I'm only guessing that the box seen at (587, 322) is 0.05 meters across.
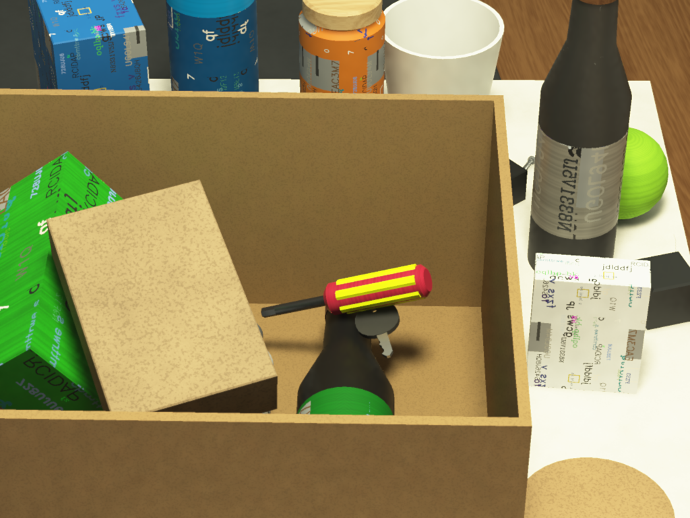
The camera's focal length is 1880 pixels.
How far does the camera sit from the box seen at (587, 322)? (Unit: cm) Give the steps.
True span ≈ 7.1 cm
Edges: (530, 319), (644, 327)
Span in the image = sqrt((644 - 530)^2 + (327 - 319)^2) = 114 px
Distance from the camera = focal length * true span / span in the image = 1880 * 7.1 / 114 = 117.1 cm
